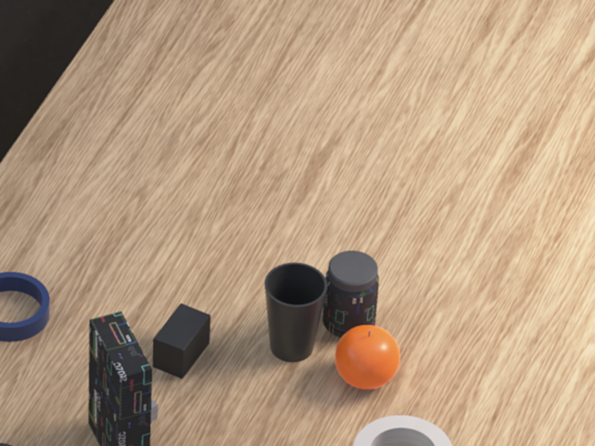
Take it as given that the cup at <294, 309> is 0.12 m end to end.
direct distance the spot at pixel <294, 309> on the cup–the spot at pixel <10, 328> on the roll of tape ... 0.35 m
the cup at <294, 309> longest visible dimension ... 0.12 m
